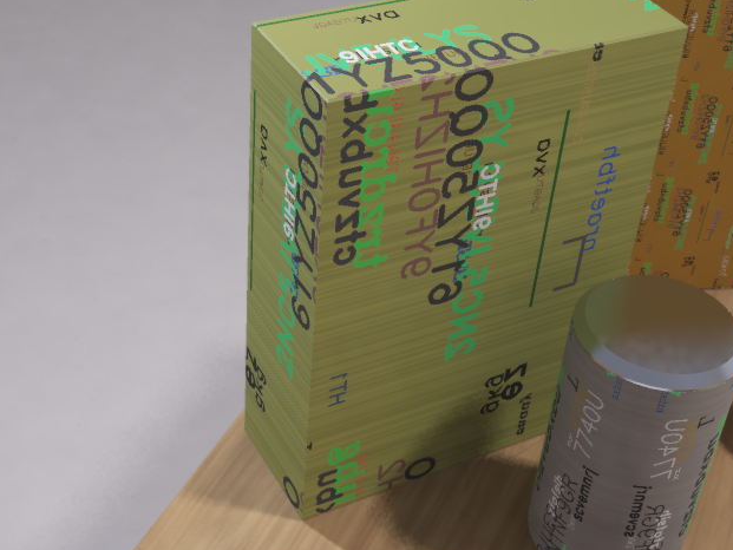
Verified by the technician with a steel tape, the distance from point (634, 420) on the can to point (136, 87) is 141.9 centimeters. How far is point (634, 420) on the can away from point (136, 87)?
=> Straight line: 141.9 centimeters.
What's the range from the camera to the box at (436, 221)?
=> 35.8 centimeters.
